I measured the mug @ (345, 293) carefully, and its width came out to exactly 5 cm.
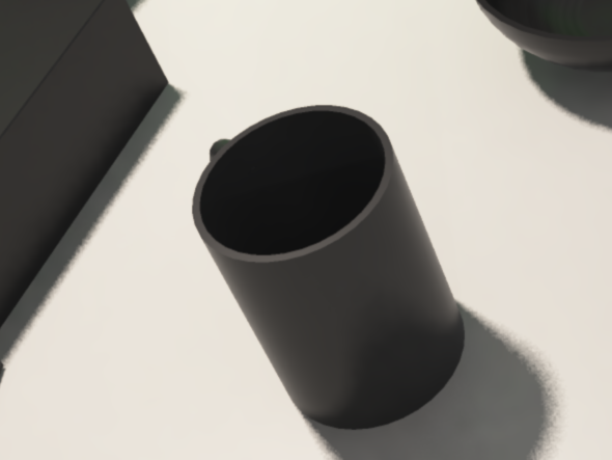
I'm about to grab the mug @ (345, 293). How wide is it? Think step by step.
Physical size = 5.0 cm (as stated)
So the width is 5.0 cm.
